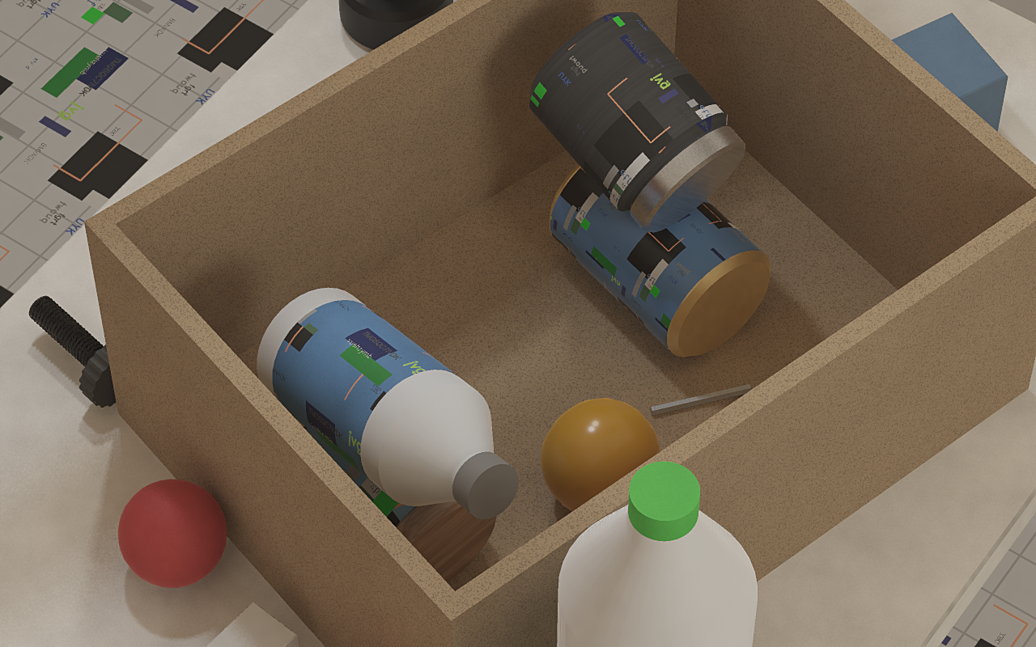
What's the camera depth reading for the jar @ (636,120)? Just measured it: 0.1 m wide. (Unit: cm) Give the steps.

Physical size = 10.0 cm (your figure)
Edges: (582, 168), (690, 72)
Size in the image = √((690 - 582)² + (168 - 72)²) = 144 px
Focal length ≈ 3170 px
Depth = focal length · physical size / size in the image = 3170 · 10.0 / 144 = 220.1 cm
